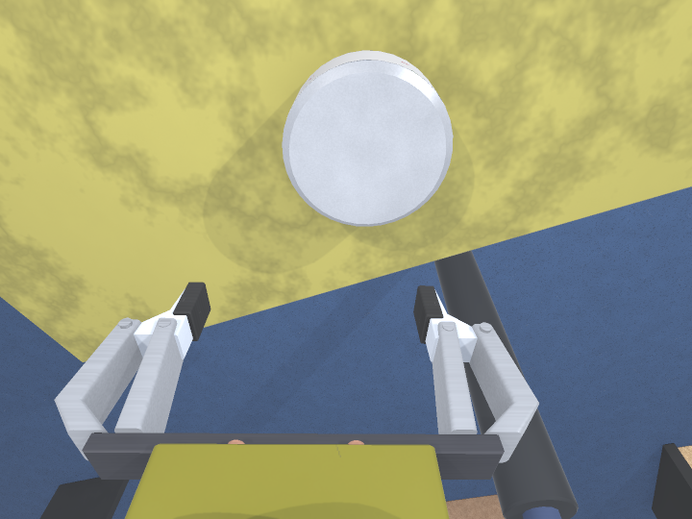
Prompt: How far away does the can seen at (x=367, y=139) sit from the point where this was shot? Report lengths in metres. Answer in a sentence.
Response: Seen from the camera, the can seen at (x=367, y=139) lies at a depth of 0.183 m.

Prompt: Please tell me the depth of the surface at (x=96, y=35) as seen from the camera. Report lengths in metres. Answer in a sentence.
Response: In camera coordinates, the surface at (x=96, y=35) has a depth of 0.19 m.

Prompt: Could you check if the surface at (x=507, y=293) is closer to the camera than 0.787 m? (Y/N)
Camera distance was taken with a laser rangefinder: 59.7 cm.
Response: Y

